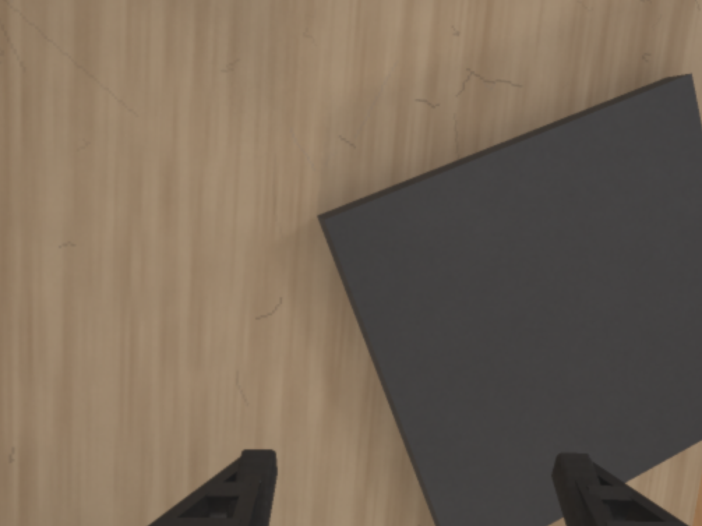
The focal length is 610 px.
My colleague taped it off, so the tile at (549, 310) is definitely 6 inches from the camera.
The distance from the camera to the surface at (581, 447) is 6 inches.
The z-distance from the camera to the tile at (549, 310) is 6 inches.
